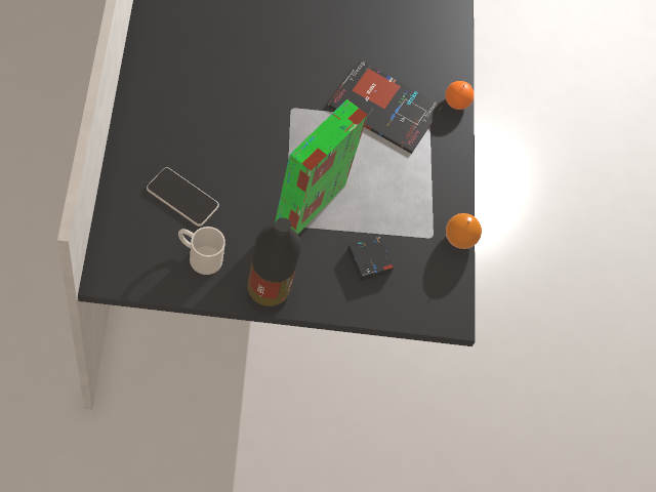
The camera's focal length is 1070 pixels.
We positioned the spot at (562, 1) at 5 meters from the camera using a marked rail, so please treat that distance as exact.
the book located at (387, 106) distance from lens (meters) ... 3.4
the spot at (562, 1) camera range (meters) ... 5
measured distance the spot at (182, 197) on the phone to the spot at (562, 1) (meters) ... 2.6
